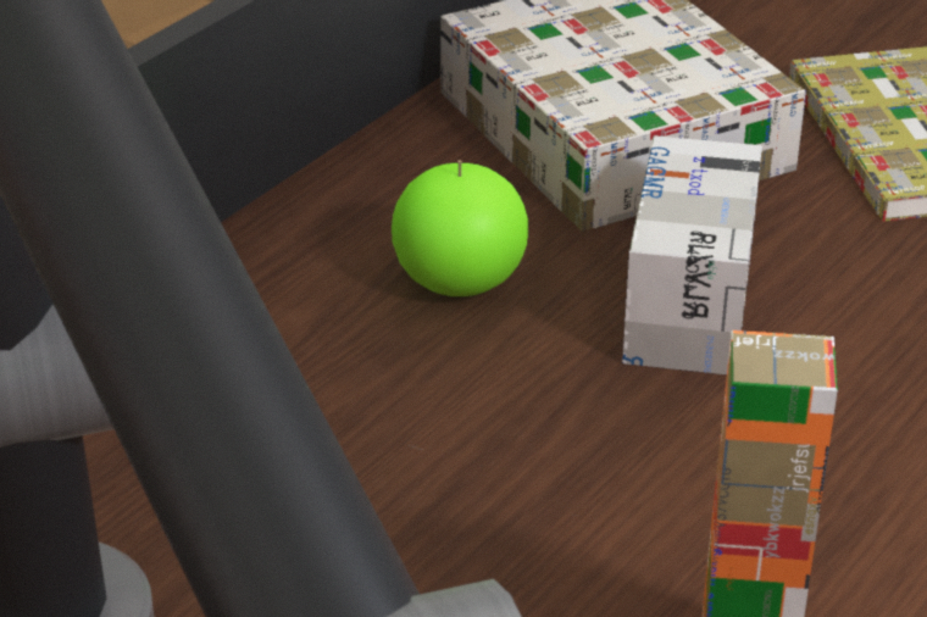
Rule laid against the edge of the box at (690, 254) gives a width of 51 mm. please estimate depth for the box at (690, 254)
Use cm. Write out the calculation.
Physical size = 5.1 cm (your figure)
Edges: (631, 248), (749, 260)
Size in the image = √((749 − 631)² + (260 − 248)²) = 119 px
Focal length ≈ 2000 px
Depth = focal length × physical size ÷ size in the image = 2000 × 5.1 ÷ 119 = 85.7 cm
